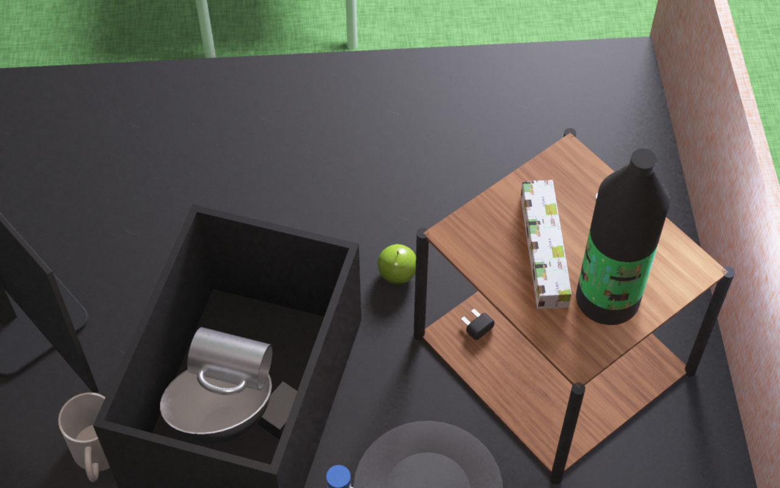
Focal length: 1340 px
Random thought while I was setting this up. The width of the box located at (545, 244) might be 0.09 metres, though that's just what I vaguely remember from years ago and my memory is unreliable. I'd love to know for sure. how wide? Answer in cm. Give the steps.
Depth ≈ 183.5 cm
Endpoints: (528, 247), (562, 241)
Size in the image = sqrt((562 - 528)^2 + (247 - 241)^2) = 35 px
True size = depth * size in the image / focal length = 183.5 * 35 / 1340 = 4.8 cm
